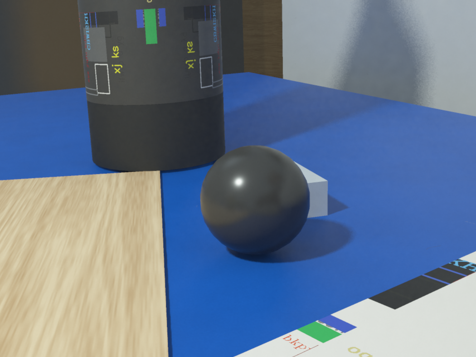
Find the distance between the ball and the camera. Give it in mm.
233 millimeters
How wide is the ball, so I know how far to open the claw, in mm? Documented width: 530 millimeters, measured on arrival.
That 530 millimeters doesn't fit this picture. I'd estimate 41 millimeters.
